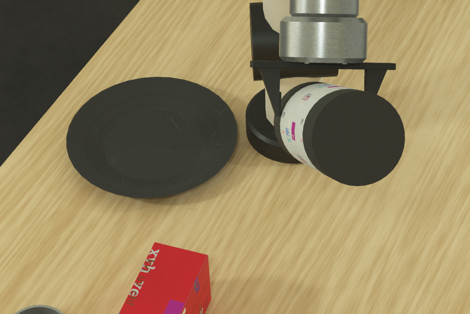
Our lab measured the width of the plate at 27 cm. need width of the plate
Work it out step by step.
Actual size = 27.0 cm (your figure)
So the width is 27.0 cm.
